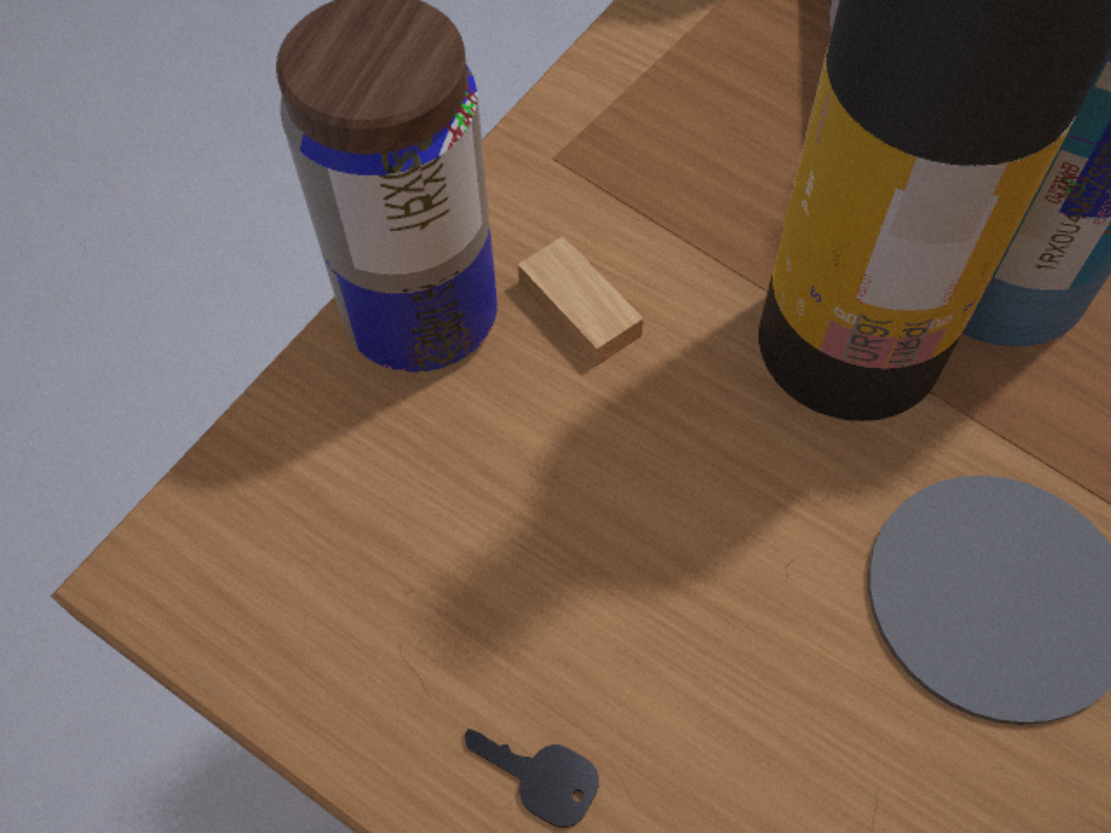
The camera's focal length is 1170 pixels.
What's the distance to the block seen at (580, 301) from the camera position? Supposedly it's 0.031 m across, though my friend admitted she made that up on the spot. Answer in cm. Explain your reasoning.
Actual size ≈ 2.8 cm
Edge pixels: (555, 322), (604, 277)
Size in pixels = sqrt((604 - 555)^2 + (322 - 277)^2) = 67 px
Distance = focal length * actual size / size in pixels = 1170 * 2.8 / 67 = 48.9 cm
